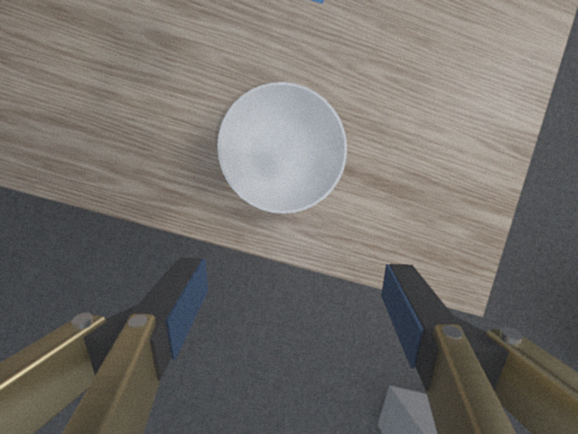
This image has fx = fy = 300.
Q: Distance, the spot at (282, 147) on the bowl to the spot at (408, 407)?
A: 1.137 m.
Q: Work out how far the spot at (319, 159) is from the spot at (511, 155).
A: 0.282 m.
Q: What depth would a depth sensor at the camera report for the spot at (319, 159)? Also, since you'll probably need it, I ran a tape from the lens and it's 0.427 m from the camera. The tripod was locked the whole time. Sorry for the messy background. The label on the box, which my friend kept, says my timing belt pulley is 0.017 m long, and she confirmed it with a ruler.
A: 0.427 m.
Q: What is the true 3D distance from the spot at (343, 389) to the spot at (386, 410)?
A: 0.197 m.
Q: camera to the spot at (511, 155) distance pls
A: 0.465 m.
